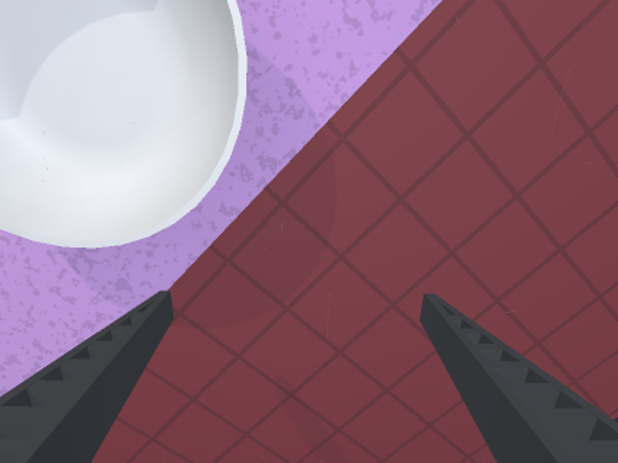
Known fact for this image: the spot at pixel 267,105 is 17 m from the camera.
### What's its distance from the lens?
17 m can't be right. It looks like about 17 centimetres.

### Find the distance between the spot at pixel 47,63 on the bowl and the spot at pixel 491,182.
21 centimetres

